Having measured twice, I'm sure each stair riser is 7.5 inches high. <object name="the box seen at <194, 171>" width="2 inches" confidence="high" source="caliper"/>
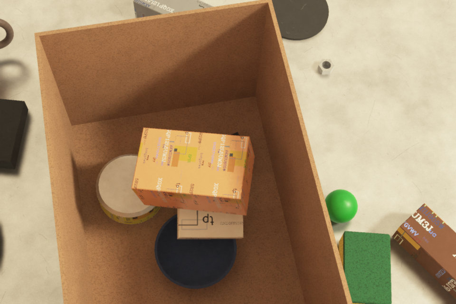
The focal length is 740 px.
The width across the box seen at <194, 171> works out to 2 inches.
